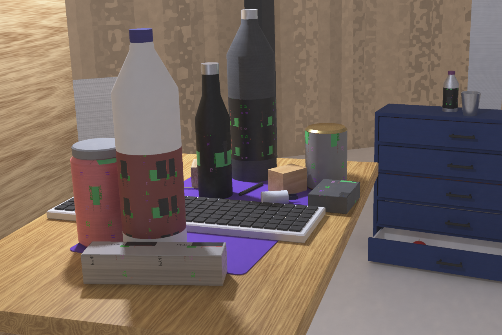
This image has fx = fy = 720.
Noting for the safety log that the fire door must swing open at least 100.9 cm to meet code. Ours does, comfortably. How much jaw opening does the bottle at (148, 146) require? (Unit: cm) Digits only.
8.5

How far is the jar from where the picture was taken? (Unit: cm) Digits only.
99.9

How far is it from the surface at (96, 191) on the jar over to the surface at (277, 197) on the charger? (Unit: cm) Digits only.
32.4

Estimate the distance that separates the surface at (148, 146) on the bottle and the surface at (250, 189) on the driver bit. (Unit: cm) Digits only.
38.6

